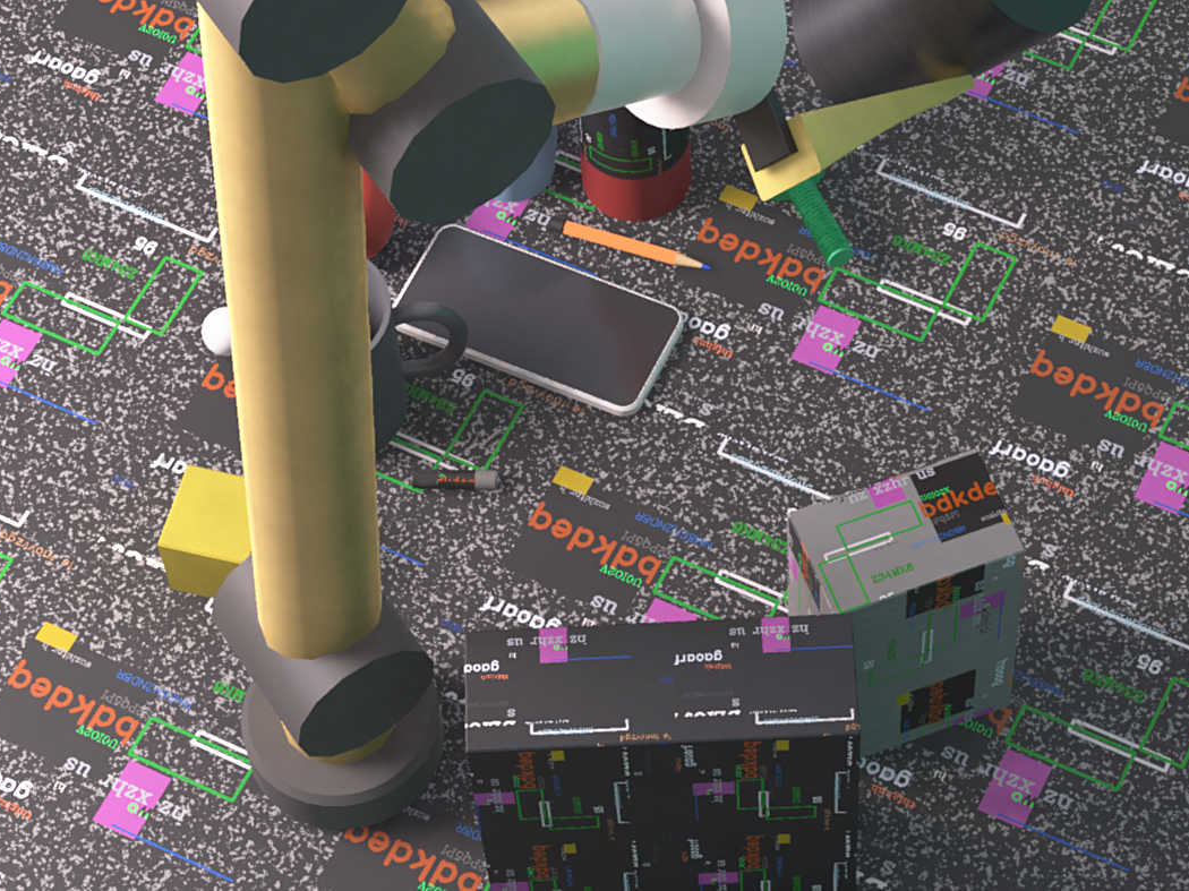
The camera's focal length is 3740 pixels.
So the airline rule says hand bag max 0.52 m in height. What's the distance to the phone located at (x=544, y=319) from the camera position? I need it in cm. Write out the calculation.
Actual size ≈ 14.7 cm
Edges: (414, 271), (662, 367)
Size in the image = √((662 − 414)² + (367 − 271)²) = 266 px
Distance = focal length × actual size / size in the image = 3740 × 14.7 / 266 = 206.7 cm
